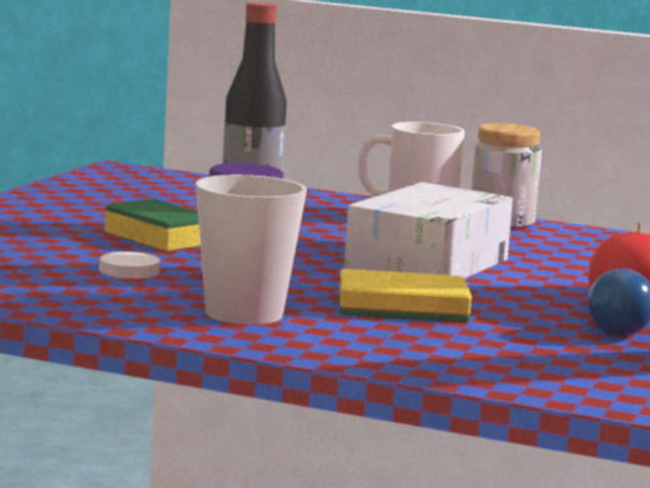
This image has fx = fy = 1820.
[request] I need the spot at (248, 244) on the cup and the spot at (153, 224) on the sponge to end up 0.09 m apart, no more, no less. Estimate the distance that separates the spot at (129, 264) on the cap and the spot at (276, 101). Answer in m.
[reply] approximately 0.24 m
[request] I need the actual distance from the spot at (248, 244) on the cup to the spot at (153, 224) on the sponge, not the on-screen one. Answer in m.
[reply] approximately 0.28 m
